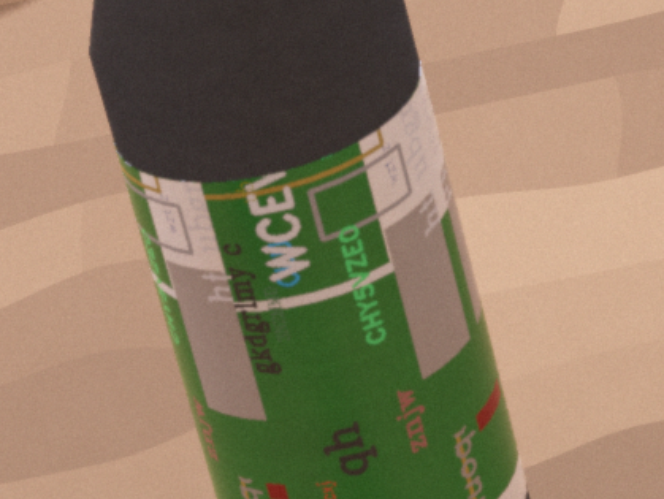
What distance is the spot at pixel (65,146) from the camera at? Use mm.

918 mm

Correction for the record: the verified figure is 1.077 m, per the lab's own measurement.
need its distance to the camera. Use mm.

1077 mm

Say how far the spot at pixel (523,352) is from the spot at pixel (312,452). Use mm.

120 mm

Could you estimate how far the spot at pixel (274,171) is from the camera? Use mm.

813 mm

